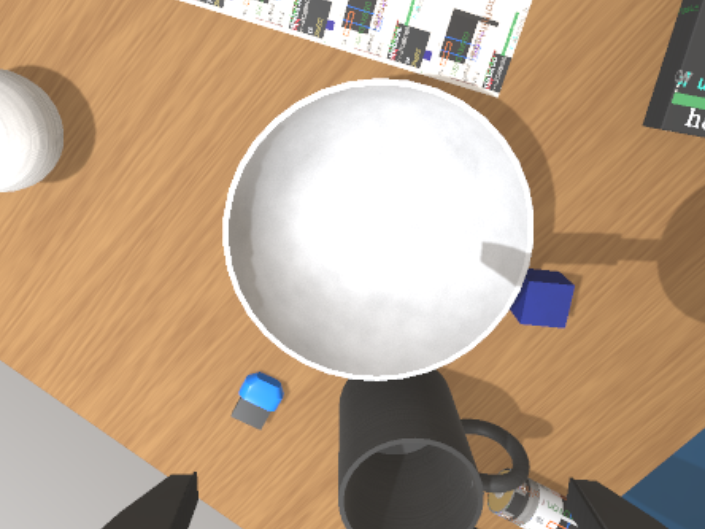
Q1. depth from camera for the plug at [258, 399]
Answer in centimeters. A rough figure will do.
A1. 40

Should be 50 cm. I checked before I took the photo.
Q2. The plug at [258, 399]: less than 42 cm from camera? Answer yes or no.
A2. No

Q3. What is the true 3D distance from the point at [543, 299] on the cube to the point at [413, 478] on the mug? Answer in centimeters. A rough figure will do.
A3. 18

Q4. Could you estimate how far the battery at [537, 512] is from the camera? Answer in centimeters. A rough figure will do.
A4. 51

